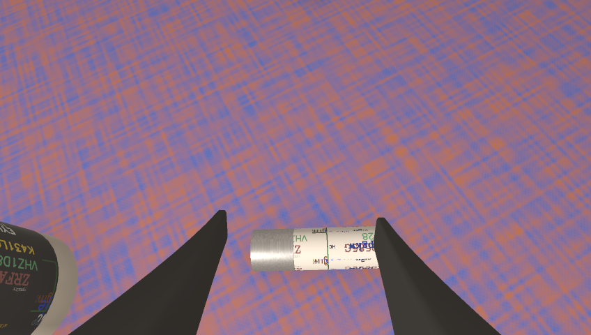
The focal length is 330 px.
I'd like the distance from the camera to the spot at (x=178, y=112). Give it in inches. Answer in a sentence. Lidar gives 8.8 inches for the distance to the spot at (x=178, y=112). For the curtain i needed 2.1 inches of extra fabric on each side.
The answer is 8.8 inches.
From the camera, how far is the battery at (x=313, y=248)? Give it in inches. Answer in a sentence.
The camera is 6.4 inches from the battery at (x=313, y=248).
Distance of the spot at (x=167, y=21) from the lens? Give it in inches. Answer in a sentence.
It's 10.1 inches away.
